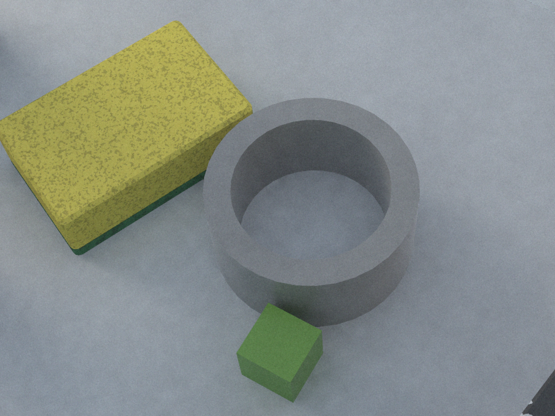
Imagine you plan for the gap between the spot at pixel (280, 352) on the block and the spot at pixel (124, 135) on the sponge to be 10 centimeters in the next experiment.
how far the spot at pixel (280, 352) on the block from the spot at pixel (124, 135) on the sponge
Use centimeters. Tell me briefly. Approximately 13.9 centimeters.
